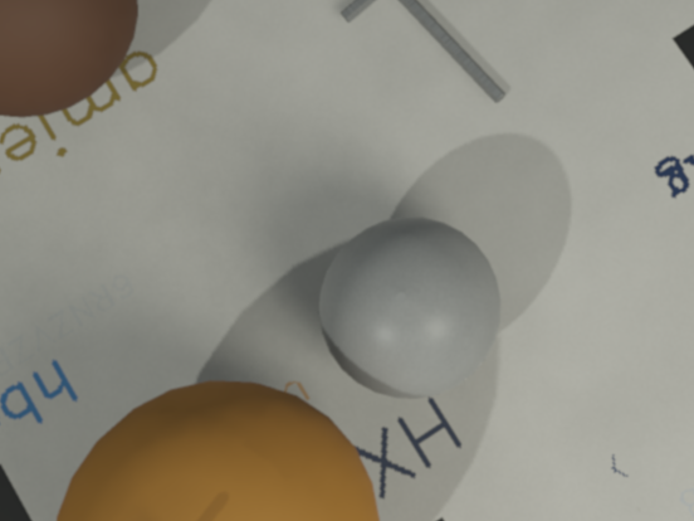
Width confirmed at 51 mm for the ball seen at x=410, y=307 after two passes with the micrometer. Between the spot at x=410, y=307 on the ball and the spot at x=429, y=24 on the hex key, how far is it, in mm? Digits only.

110

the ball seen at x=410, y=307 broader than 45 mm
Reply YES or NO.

YES

